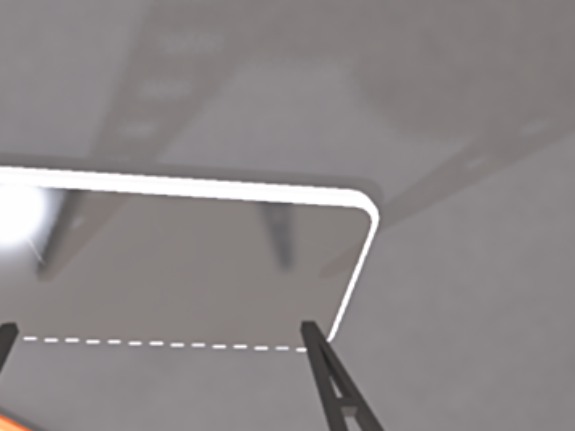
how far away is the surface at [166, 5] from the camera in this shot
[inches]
3.9
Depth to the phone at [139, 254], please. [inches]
4.9
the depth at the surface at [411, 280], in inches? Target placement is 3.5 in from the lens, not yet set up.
6.6
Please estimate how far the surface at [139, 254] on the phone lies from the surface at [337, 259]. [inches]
2.7
